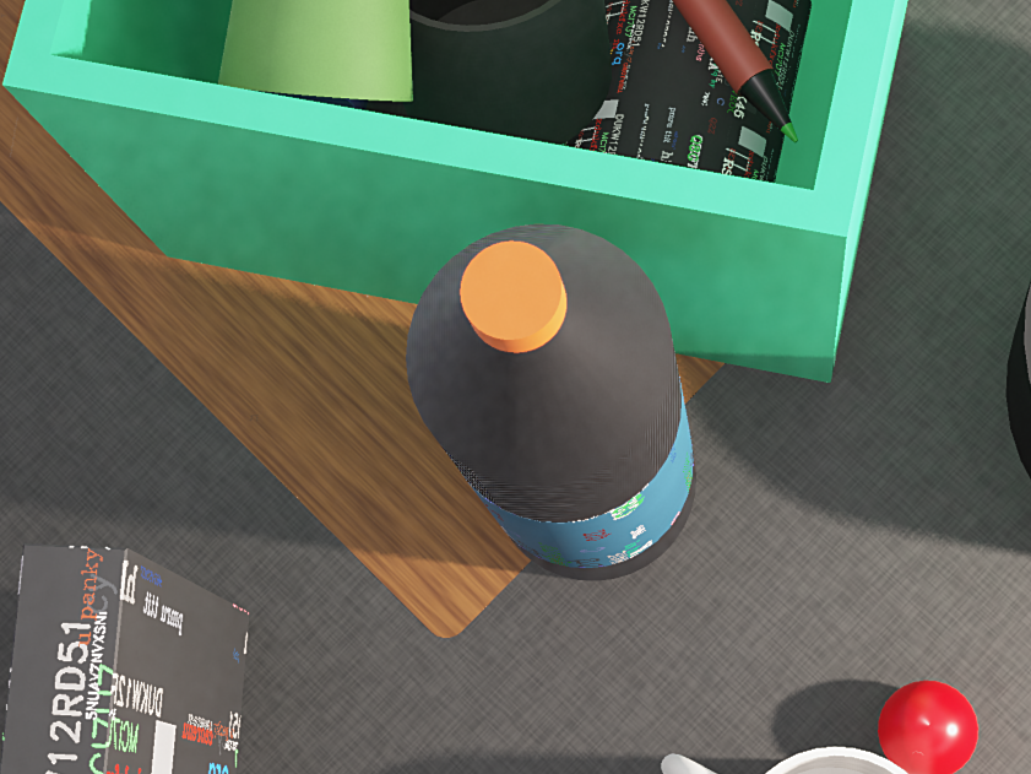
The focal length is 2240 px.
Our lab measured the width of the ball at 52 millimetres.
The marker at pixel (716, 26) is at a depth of 1182 millimetres.
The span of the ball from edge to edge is 52 millimetres.
